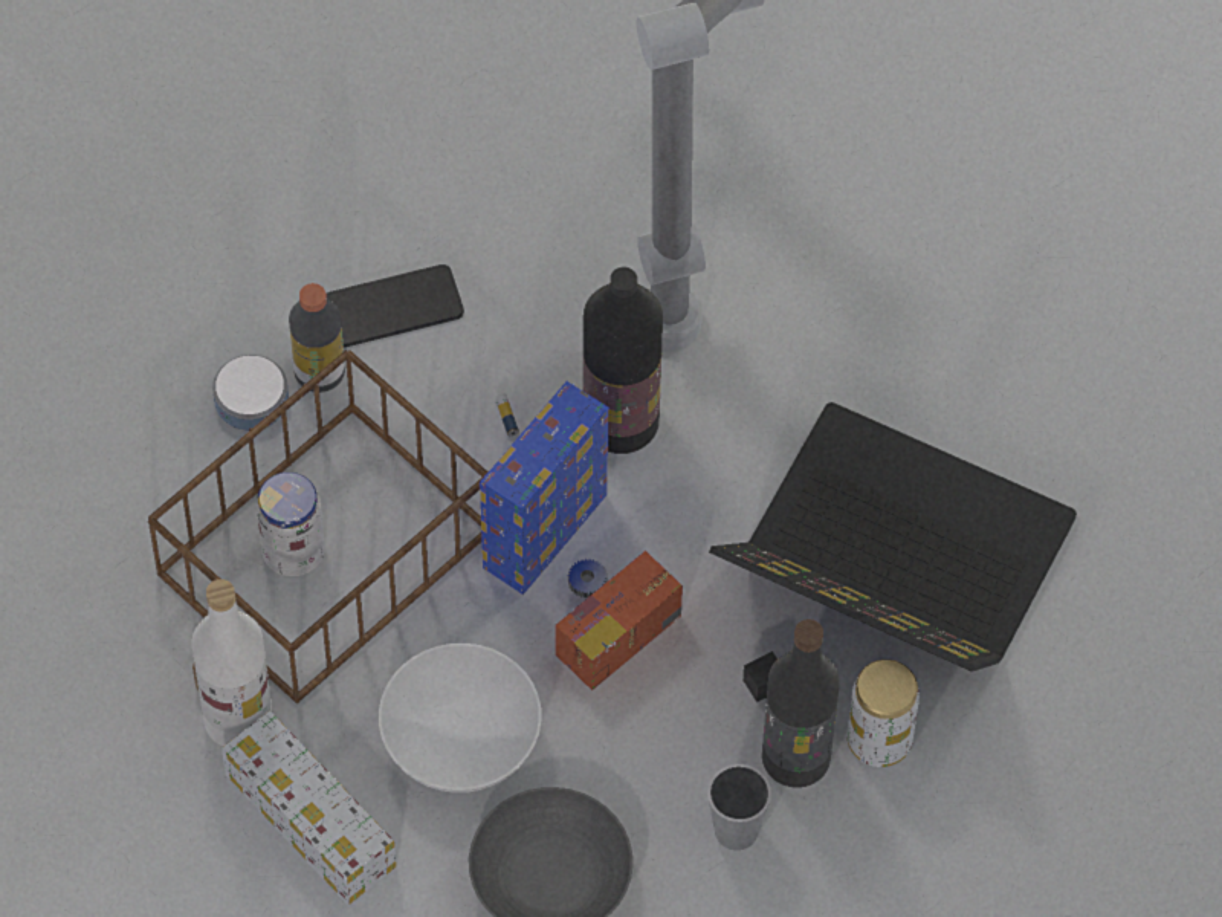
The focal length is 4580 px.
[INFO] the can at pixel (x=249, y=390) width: 0.09 m.
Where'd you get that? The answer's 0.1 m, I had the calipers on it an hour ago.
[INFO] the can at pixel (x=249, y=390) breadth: 0.1 m.
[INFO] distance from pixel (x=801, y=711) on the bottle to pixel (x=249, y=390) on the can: 0.91 m.
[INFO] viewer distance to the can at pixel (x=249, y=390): 5.97 m.
